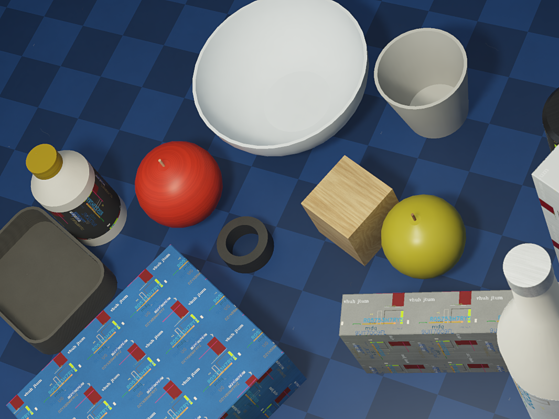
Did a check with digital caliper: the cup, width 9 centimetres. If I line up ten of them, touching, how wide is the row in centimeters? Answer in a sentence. It works out to 90 centimetres.
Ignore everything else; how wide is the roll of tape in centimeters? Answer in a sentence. The roll of tape measures 5 centimetres across.
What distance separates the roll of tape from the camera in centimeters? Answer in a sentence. In camera coordinates, the roll of tape has a depth of 137 centimetres.
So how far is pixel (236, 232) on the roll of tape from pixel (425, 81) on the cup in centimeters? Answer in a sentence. Going straight from pixel (236, 232) on the roll of tape to pixel (425, 81) on the cup covers 25 centimetres.
